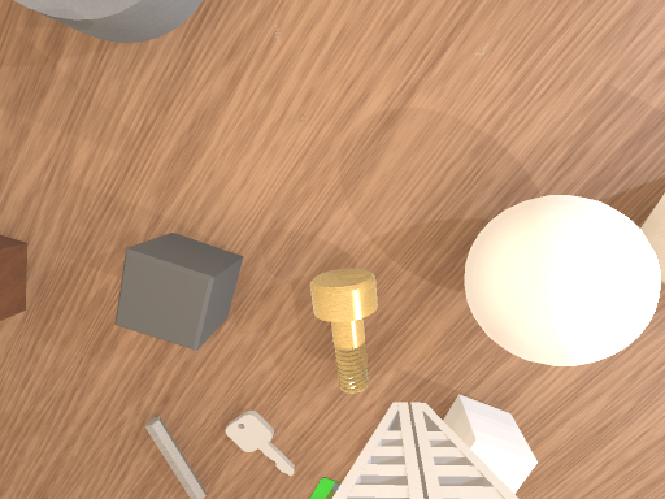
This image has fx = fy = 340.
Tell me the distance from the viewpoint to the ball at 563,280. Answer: Around 9.8 centimetres
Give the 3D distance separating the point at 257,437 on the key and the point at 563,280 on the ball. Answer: Around 18.3 centimetres
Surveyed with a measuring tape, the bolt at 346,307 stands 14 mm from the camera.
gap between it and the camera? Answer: I think there's been a mix-up: it looks like 14.4 centimetres, not 14 mm.
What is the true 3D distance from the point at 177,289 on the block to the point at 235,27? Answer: Around 11.1 centimetres
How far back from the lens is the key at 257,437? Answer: Around 19.8 centimetres
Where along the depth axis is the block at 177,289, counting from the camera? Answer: Around 14.4 centimetres
